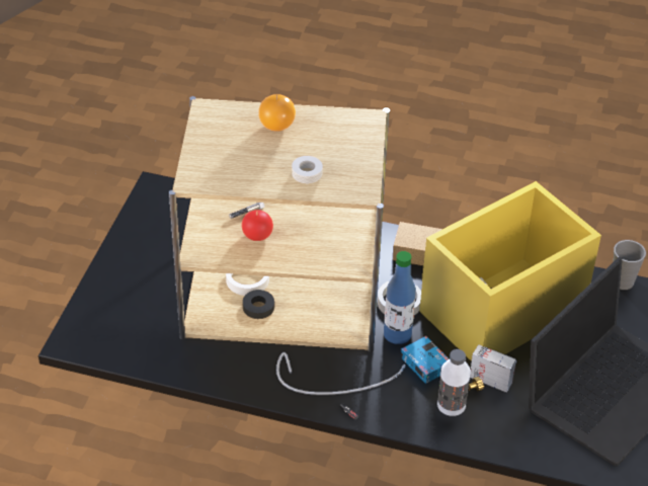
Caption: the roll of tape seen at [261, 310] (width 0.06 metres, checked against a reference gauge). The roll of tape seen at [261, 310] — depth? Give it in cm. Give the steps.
Physical span = 6.0 cm, as given
Edges: (243, 304), (273, 304)
Apparent span = 273 − 243 = 30 px
Focal length ≈ 1460 px
Distance from the camera = focal length × physical span ÷ apparent span = 1460 × 6.0 ÷ 30 = 292.0 cm
